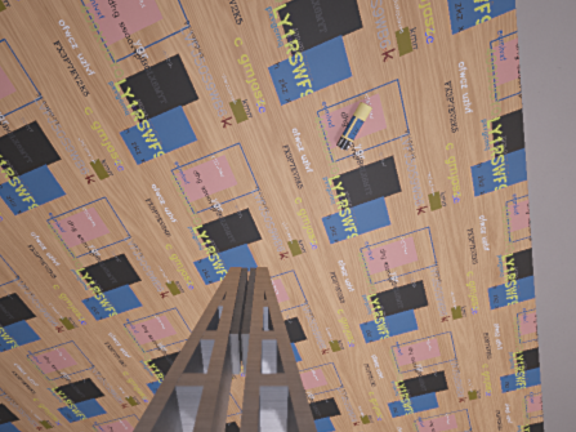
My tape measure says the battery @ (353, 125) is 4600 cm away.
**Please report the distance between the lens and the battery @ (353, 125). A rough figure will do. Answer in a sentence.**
That 4600 cm doesn't fit this picture. I'd estimate 33 cm.

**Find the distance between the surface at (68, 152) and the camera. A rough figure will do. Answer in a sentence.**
The surface at (68, 152) sits about 35 cm away.

